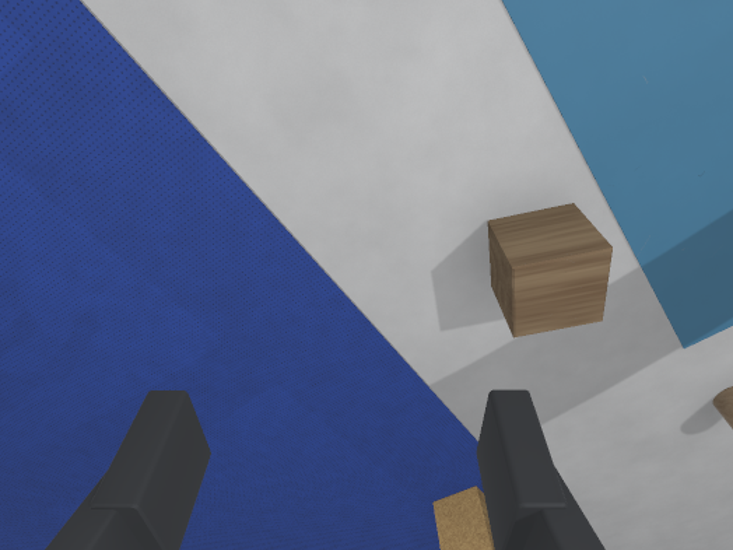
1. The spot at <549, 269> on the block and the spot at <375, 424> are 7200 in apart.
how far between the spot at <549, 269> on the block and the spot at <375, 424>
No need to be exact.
7200 in can't be right. It looks like about 59 in.
